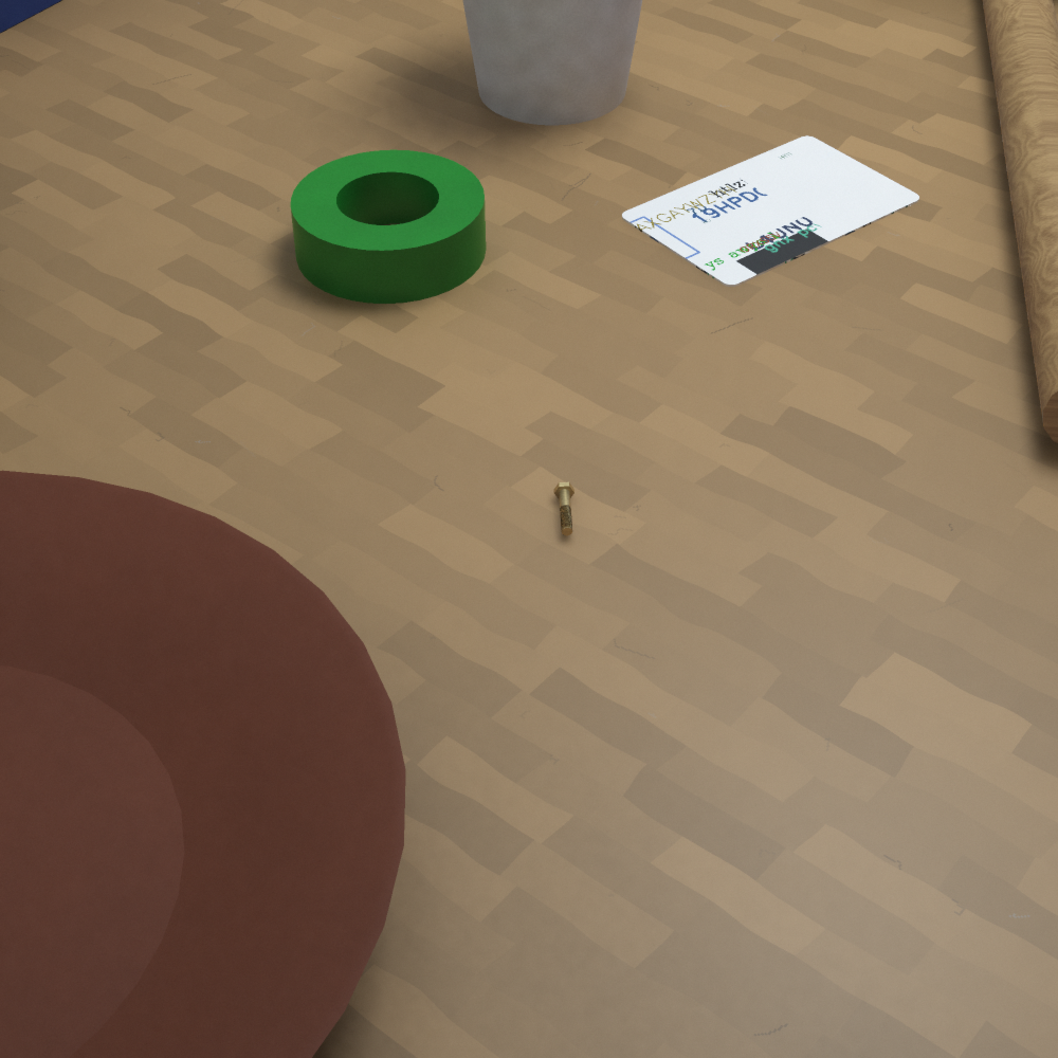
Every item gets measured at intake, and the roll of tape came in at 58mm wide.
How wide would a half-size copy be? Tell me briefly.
That comes to 29mm.
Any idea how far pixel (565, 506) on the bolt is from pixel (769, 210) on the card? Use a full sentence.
The segment joining pixel (565, 506) on the bolt and pixel (769, 210) on the card has a length of 165mm.
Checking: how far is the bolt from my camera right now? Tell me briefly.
The distance between the lens and the bolt is 457mm.
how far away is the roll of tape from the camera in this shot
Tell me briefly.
The depth of the roll of tape is 521mm.
